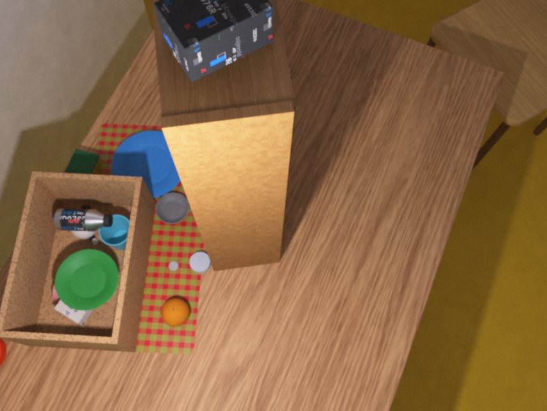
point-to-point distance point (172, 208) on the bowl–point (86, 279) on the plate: 0.9 feet.
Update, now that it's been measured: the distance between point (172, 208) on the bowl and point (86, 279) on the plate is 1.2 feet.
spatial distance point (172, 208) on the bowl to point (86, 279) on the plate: 1.2 feet.
